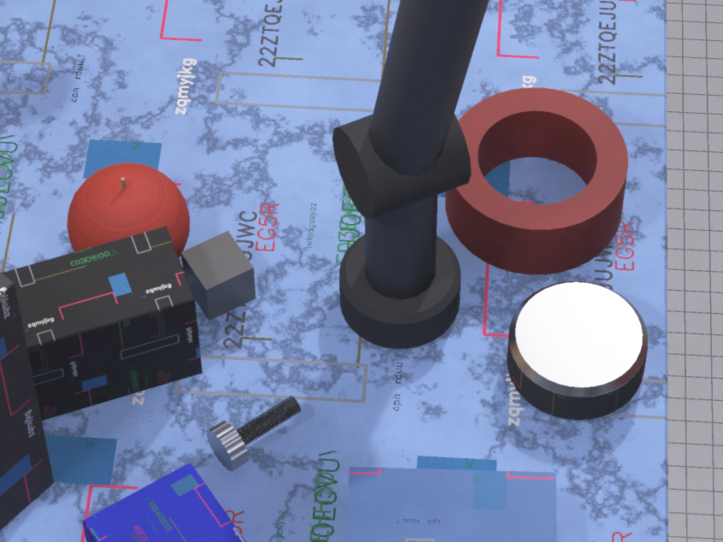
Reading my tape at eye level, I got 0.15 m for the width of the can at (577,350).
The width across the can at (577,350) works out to 0.15 m.
